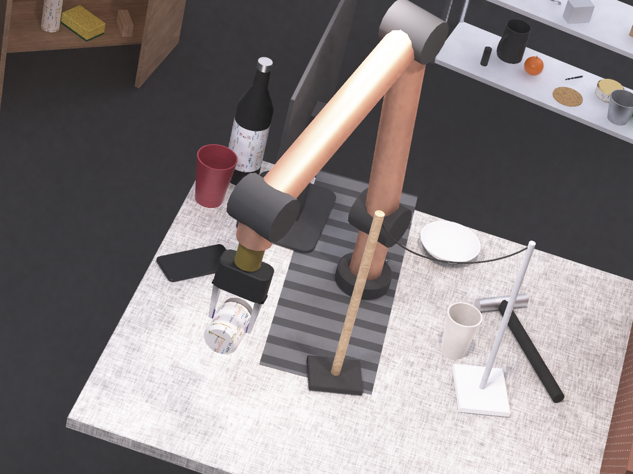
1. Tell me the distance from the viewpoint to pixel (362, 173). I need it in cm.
549
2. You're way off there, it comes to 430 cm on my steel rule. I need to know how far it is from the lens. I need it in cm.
430
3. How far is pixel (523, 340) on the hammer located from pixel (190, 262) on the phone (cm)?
53
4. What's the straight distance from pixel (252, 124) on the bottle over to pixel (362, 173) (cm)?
115
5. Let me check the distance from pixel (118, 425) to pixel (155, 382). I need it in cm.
11
